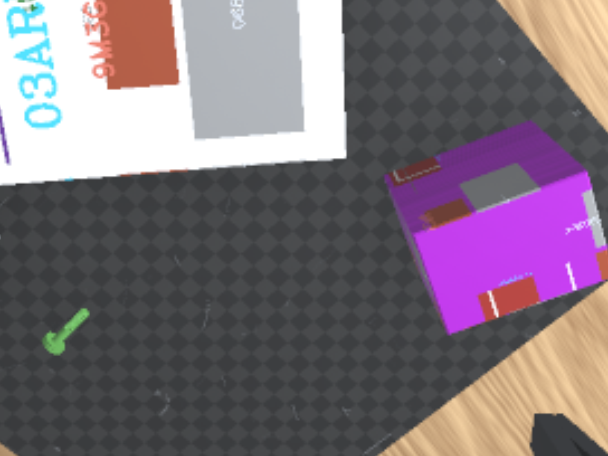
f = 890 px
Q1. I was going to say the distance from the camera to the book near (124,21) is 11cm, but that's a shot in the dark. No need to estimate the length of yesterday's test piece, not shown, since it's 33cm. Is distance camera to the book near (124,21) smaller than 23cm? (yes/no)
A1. no

